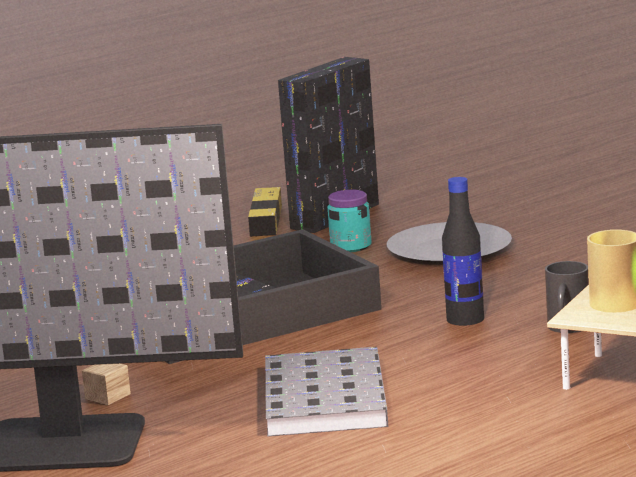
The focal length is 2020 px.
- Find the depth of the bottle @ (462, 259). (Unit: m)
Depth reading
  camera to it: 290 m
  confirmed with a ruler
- That 290 m doesn't fit this picture. I'd estimate 3.14 m.
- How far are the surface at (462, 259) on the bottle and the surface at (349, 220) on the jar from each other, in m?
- 0.45 m
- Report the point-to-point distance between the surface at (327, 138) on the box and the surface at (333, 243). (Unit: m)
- About 0.22 m apart.
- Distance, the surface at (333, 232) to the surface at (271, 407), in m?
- ~0.78 m
